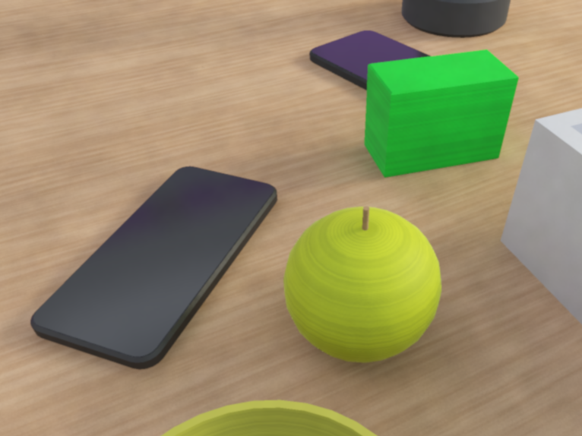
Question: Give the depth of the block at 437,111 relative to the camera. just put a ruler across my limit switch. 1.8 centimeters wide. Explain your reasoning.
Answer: Real size ~ 9.1 cm
Edge pixels: (366, 122), (511, 104)
Size in pixels = sqrt((511 - 366)**2 + (122 - 104)**2) = 146 px
Focal length ~ 560 px
Distance = focal length * real size / size in pixels = 560 * 9.1 / 146 = 34.9 cm
